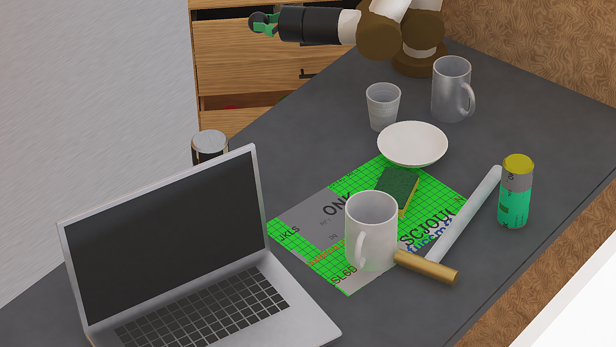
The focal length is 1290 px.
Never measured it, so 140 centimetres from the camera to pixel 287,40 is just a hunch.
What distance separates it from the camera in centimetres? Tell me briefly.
Close to 253 centimetres.
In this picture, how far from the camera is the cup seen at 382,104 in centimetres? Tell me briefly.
Approximately 240 centimetres.
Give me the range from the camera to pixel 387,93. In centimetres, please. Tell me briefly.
245 centimetres from the camera.
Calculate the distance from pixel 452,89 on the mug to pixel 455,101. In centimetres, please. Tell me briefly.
About 3 centimetres apart.
